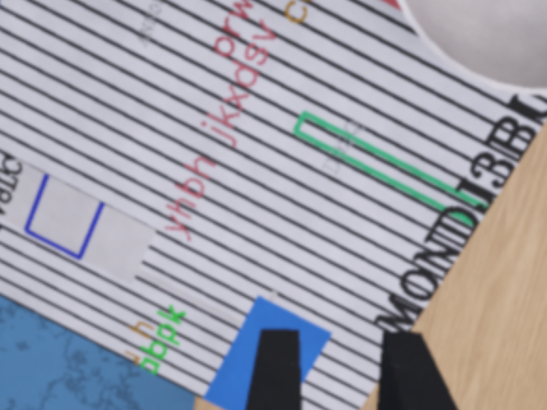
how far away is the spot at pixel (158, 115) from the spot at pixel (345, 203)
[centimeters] 13.1
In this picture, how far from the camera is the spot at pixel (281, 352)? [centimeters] 10.9
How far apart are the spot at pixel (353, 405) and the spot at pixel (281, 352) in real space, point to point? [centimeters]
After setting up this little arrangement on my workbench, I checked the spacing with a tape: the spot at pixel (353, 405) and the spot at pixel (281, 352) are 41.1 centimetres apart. 41.1
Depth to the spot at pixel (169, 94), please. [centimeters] 45.3
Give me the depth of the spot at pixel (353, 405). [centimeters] 50
